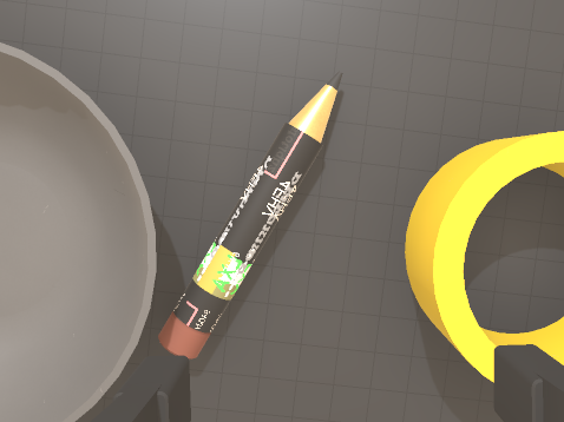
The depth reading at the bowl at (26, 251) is 9 inches.
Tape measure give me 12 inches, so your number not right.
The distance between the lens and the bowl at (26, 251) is 12 inches.
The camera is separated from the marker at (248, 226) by 11 inches.
